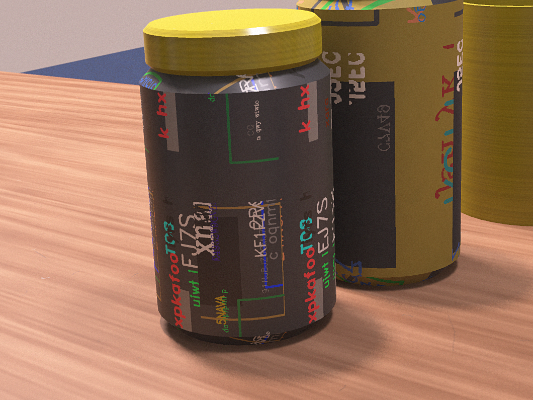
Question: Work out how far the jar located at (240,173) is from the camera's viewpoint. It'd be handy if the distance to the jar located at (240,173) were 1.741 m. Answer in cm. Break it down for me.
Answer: Physical size ≈ 12.2 cm
Edges: (230, 9), (253, 344)
Size in the image = √((253 - 230)² + (344 - 9)²) = 336 px
Focal length ≈ 1010 px
Distance = focal length · physical size / size in the image = 1010 · 12.2 / 336 = 36.7 cm
